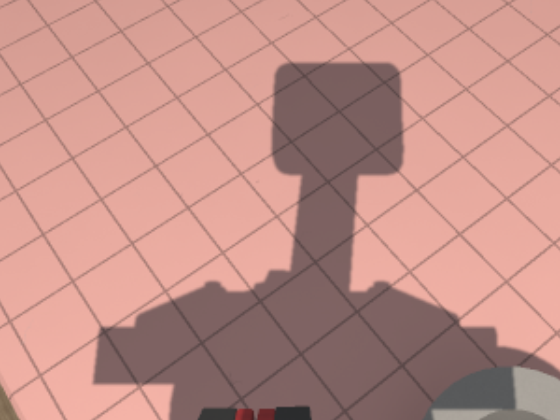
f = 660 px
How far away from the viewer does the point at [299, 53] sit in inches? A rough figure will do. ~10in.
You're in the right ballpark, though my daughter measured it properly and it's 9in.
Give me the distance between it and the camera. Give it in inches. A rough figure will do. 9in.
